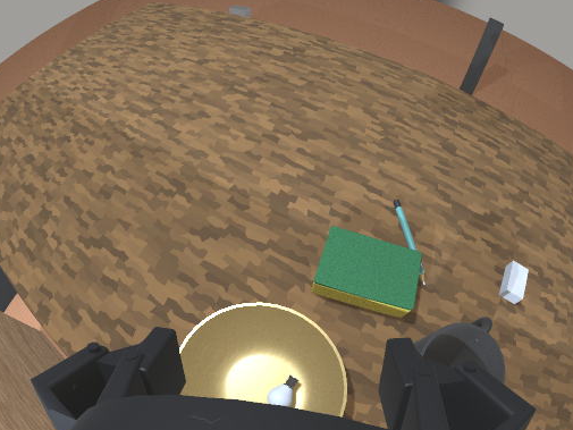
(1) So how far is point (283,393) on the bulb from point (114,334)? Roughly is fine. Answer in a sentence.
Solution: The distance from point (283,393) on the bulb to point (114,334) is 8in.
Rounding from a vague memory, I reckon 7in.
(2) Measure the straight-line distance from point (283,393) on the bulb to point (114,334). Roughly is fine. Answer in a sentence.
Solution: Measured in 3D, the distance from point (283,393) on the bulb to point (114,334) is 8in.
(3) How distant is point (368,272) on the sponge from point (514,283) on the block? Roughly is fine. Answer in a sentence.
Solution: Measured in 3D, the distance from point (514,283) on the block to point (368,272) on the sponge is 8in.
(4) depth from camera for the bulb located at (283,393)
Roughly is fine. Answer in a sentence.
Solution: The distance between the lens and the bulb located at (283,393) is 11in.
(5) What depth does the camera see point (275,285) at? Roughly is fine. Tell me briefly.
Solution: The camera sees point (275,285) at a depth of 15in.
